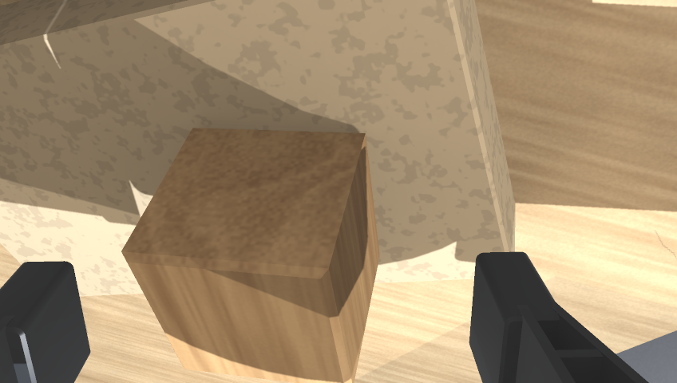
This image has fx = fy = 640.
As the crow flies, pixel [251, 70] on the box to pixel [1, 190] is 3.3 in.
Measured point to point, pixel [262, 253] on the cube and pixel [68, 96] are 2.4 in apart.
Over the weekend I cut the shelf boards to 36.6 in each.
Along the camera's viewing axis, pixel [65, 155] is 5.7 in out.
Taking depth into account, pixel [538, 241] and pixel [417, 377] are 3.3 in apart.
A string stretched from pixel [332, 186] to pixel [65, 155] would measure 2.8 in.
